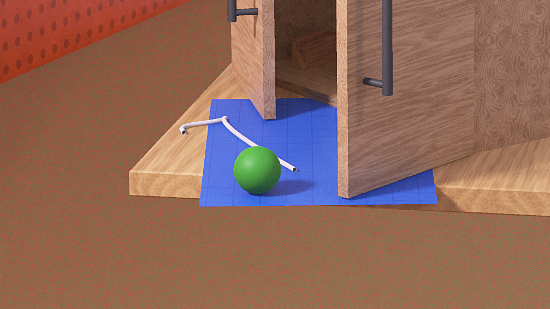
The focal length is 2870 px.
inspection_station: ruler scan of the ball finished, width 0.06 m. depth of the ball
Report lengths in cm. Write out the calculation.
Actual size ≈ 6.0 cm (given)
Edge pixels: (234, 169), (281, 169)
Size in pixels = 281 − 234 = 47 px
Distance from the camera = focal length × actual size ÷ size in pixels = 2870 × 6.0 ÷ 47 = 366.4 cm
